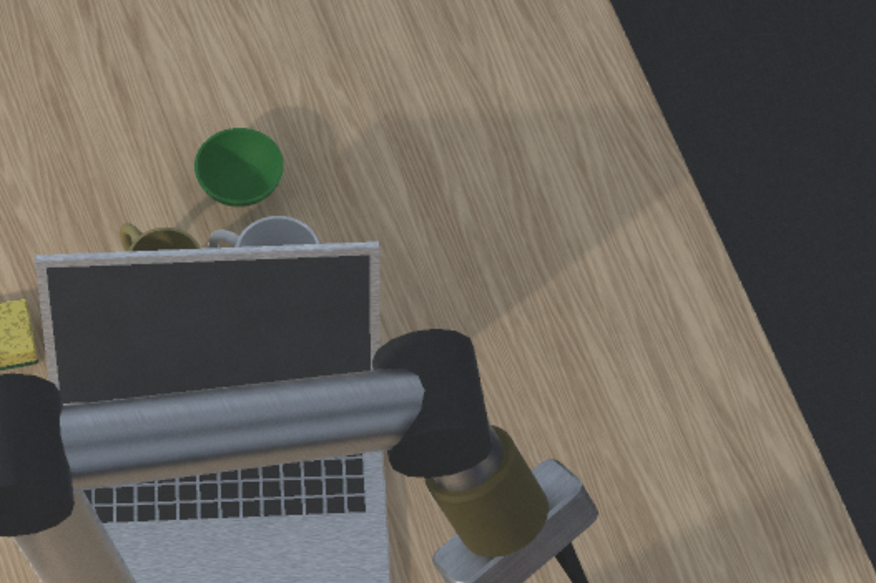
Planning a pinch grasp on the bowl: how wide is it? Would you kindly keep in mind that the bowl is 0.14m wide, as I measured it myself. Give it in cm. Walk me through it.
Real span ≈ 14.0 cm, as given
So the width is 14.0 cm.
